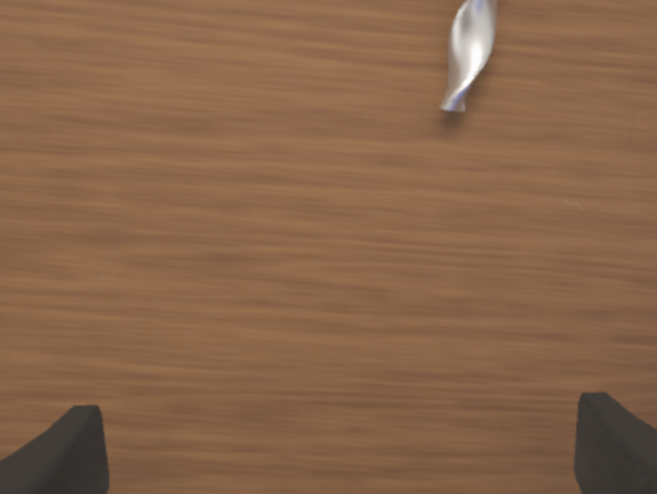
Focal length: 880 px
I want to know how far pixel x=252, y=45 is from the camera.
That's 177 millimeters.
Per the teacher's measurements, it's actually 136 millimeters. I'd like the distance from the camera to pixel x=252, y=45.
The depth is 136 millimeters.
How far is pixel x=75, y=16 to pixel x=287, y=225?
Straight line: 46 millimeters.
